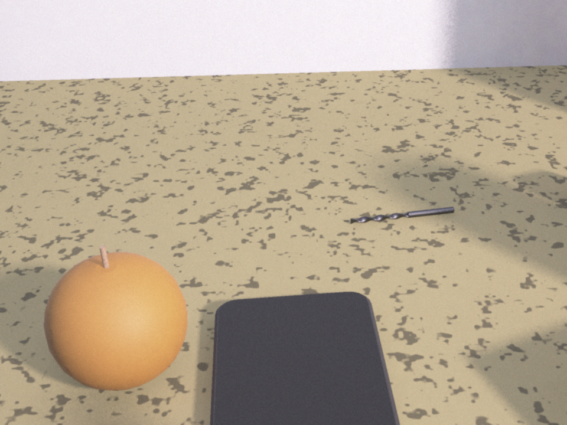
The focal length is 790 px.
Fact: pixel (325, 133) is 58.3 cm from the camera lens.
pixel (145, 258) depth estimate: 35.4 cm
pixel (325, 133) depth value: 58.3 cm
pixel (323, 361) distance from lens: 35.5 cm
